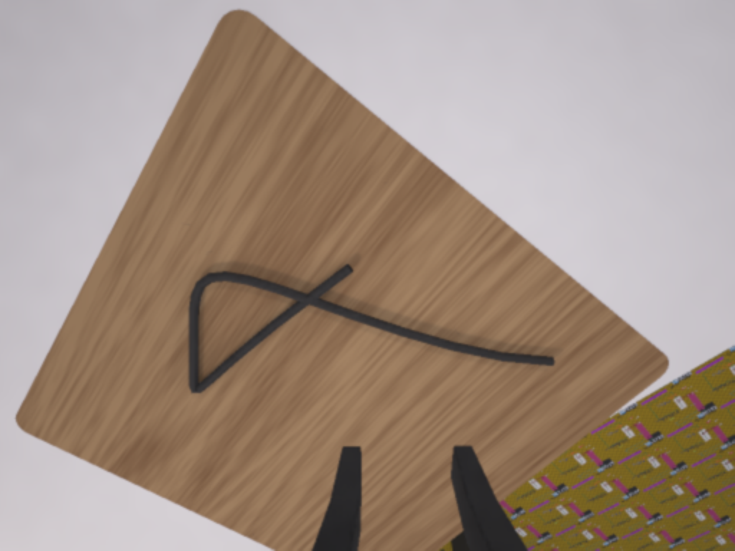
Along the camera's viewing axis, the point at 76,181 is 19.7 cm out.
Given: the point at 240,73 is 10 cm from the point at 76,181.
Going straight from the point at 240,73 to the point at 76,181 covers 10 cm.
